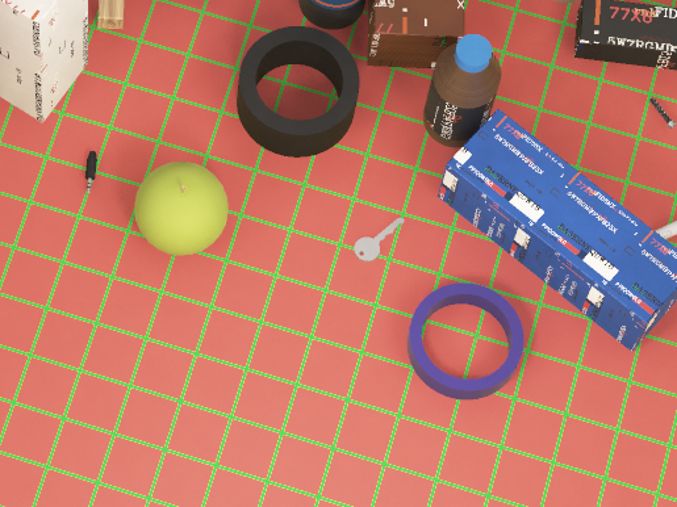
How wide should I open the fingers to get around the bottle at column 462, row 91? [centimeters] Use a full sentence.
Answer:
The width across the bottle at column 462, row 91 works out to 5 centimetres.
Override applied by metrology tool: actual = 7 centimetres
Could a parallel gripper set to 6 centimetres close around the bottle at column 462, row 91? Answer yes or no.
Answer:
no
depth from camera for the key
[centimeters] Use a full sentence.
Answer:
The camera sees the key at a depth of 321 centimetres.
